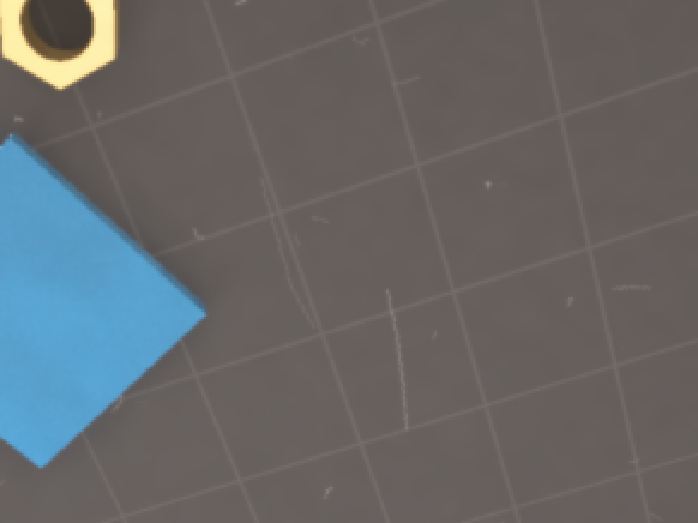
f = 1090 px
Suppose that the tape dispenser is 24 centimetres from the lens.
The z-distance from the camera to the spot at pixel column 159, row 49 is 20.2 centimetres.
